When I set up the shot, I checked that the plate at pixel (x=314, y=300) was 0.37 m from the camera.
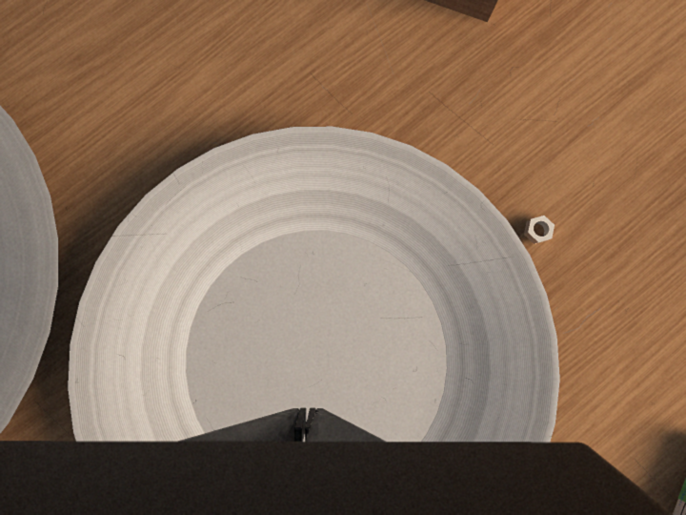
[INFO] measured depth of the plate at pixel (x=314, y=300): 0.37 m.
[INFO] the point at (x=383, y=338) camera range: 0.37 m.
